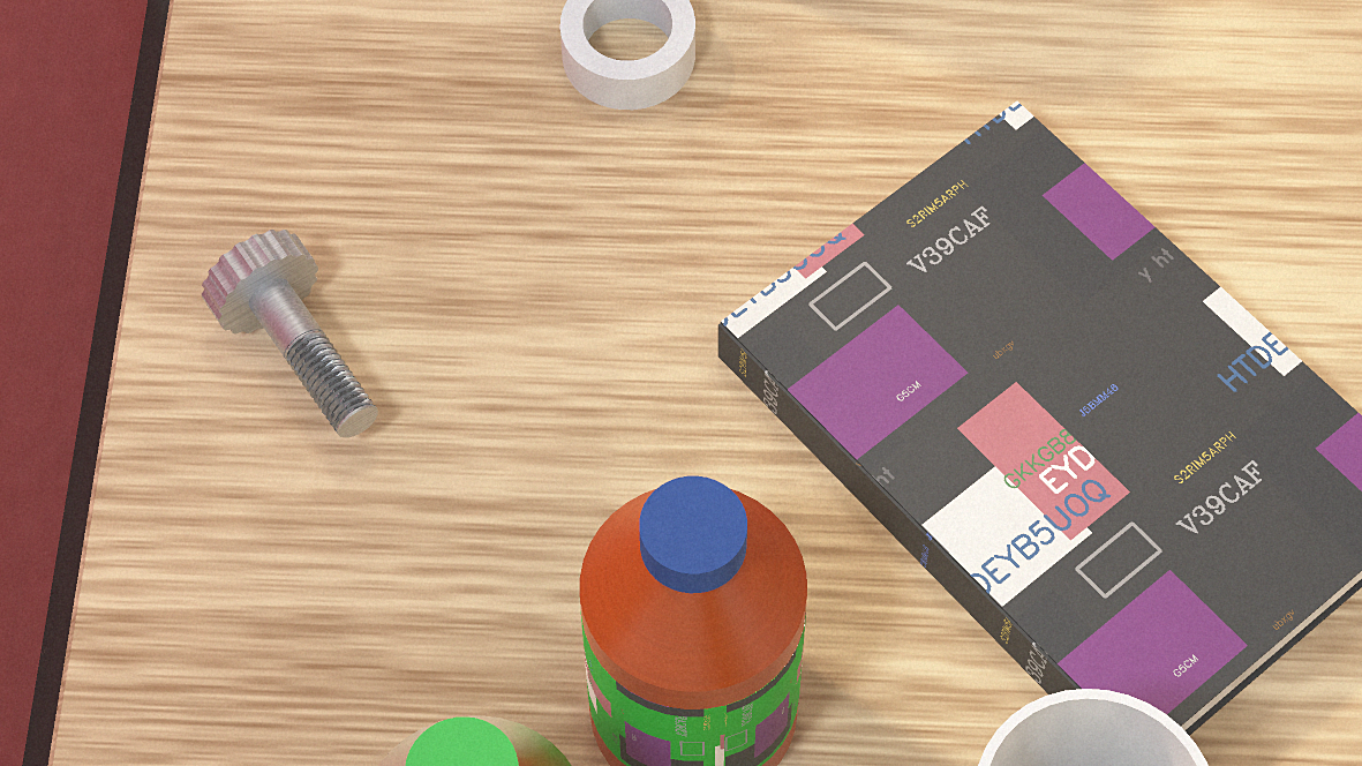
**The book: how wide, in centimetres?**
14

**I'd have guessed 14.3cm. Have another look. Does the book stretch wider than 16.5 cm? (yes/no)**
No.

